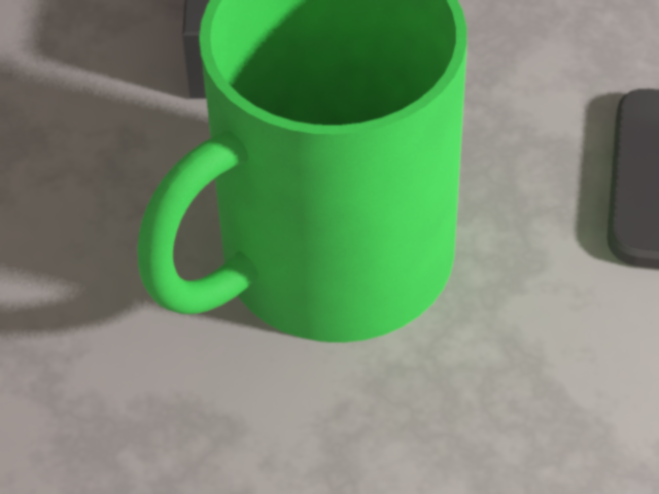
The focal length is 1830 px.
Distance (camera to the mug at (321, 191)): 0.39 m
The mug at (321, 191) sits 0.39 m from the camera.
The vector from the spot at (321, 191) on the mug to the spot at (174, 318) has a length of 0.069 m.
